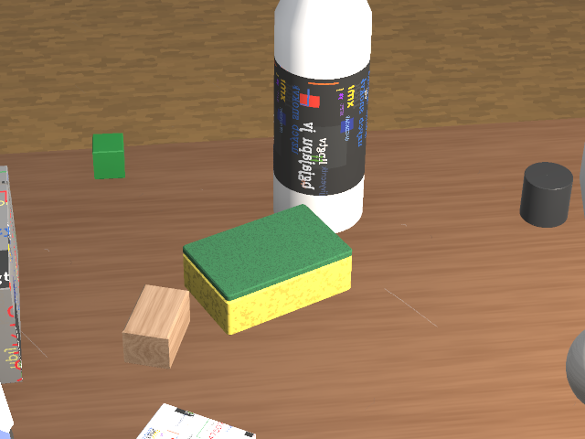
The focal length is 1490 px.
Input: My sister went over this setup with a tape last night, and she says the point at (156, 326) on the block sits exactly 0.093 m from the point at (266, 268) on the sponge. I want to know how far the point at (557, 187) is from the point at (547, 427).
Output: Around 0.23 m
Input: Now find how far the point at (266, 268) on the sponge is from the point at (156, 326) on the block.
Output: 0.093 m
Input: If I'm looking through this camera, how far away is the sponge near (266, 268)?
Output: Around 1.056 m
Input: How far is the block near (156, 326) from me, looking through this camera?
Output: Around 1.015 m
